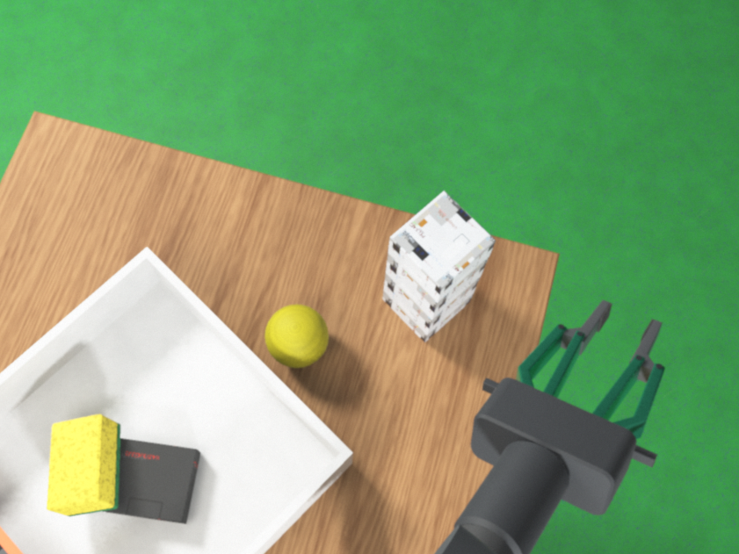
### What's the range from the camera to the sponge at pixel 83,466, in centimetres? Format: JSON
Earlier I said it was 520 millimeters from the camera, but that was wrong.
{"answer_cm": 83.4}

